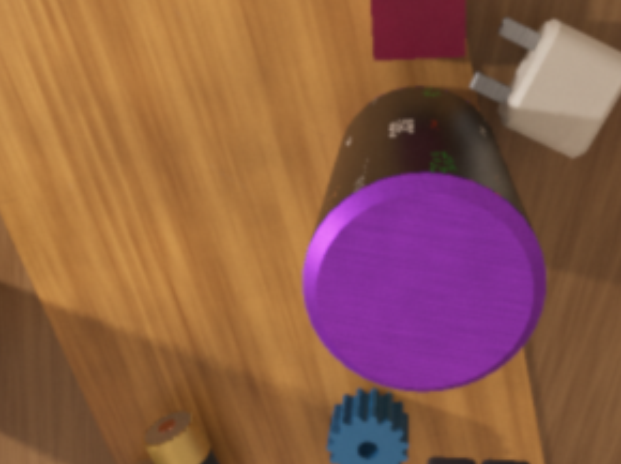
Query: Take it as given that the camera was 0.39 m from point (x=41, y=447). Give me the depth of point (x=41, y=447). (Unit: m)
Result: 0.39 m.
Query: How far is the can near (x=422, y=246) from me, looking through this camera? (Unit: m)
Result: Approximately 0.19 m.
